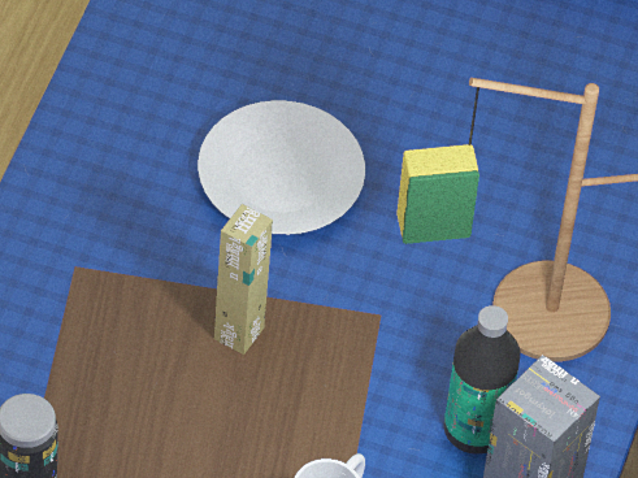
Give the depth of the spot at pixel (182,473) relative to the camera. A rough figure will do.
Around 14 feet.
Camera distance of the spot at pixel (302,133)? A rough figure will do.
Around 14 feet.
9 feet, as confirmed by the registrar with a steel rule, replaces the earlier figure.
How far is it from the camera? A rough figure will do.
9 feet.
